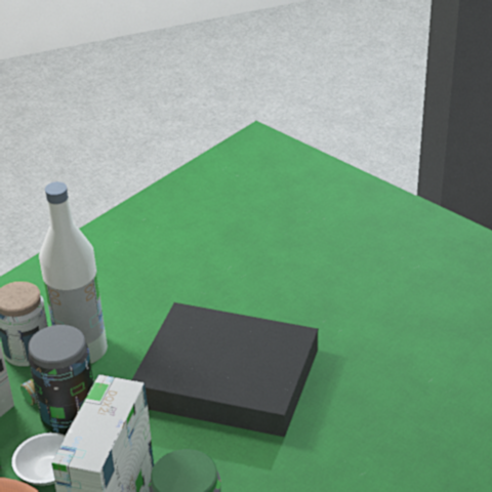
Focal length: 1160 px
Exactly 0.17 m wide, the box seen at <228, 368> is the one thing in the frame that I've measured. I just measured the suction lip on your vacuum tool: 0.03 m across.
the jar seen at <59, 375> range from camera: 1.12 m
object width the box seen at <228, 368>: 0.17 m
